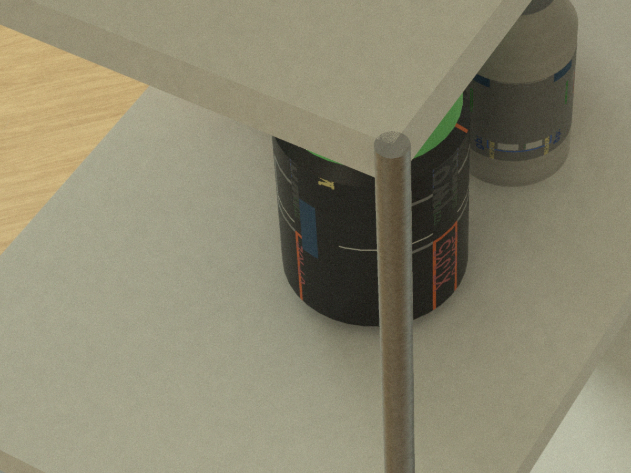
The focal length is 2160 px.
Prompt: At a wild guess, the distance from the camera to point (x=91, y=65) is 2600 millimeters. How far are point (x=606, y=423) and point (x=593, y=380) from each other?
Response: 27 millimeters

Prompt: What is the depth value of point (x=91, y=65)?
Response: 2539 millimeters

